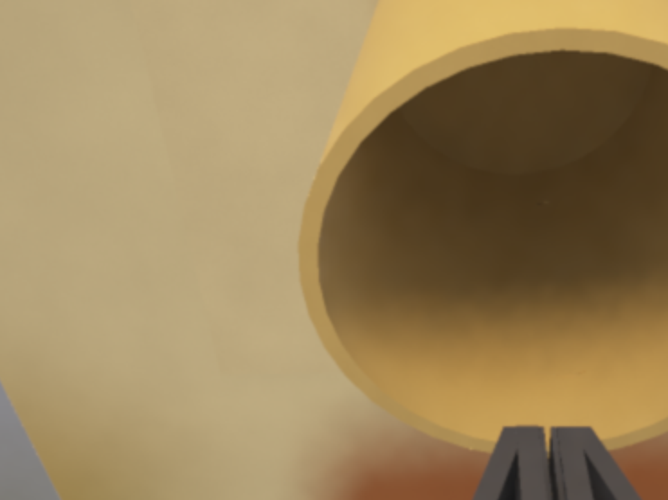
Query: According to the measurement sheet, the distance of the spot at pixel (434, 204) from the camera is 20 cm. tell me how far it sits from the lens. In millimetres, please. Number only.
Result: 200
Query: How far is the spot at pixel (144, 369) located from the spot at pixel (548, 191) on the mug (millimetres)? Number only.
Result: 158
